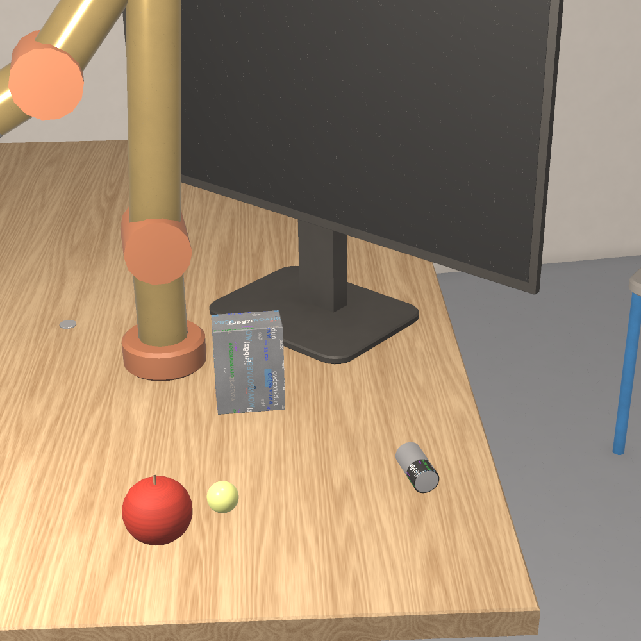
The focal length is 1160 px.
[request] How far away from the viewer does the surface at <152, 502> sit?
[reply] 100.1 cm
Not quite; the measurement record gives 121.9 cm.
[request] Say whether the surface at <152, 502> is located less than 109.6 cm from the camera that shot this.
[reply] nope
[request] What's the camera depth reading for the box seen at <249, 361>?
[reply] 146 cm
